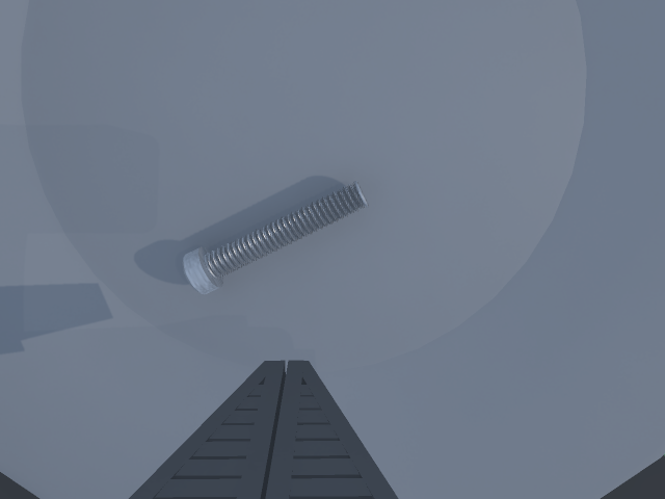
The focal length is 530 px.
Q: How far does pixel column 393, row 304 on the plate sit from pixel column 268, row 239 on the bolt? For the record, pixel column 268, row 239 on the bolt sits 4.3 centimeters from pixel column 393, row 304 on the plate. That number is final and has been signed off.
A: 4.3 centimeters
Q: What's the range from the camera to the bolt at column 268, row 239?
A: 14.9 centimeters
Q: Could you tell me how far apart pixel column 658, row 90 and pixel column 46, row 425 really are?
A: 19.9 centimeters
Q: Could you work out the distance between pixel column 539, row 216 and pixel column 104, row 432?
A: 14.7 centimeters
